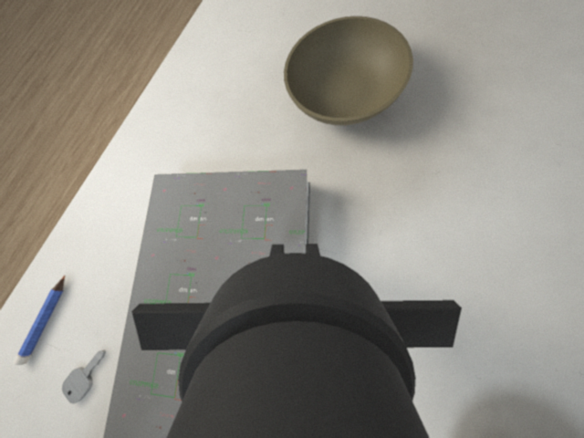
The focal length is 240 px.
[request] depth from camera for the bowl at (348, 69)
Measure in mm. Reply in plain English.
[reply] Roughly 243 mm.
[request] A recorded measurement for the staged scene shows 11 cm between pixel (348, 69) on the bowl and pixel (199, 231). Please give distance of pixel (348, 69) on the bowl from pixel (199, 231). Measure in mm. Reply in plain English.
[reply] 110 mm, as you mentioned.
